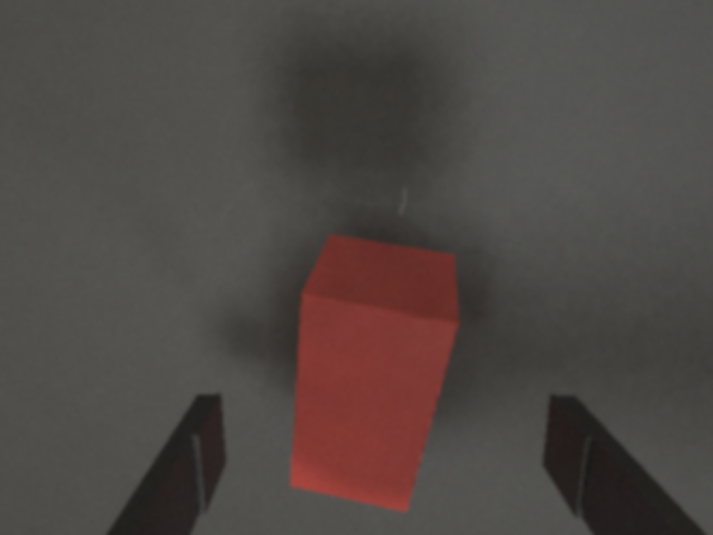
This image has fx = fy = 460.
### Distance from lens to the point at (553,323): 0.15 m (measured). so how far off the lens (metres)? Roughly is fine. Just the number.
0.15

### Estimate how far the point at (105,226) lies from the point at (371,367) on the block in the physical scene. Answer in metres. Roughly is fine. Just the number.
0.11

